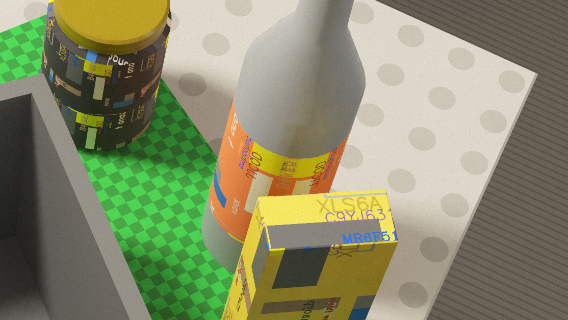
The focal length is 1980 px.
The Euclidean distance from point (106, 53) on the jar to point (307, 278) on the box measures 203 millimetres.
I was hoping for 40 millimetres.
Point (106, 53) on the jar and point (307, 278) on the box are 203 millimetres apart.
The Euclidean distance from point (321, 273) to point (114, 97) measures 207 millimetres.
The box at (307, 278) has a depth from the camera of 1201 millimetres.
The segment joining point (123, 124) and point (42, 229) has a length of 127 millimetres.
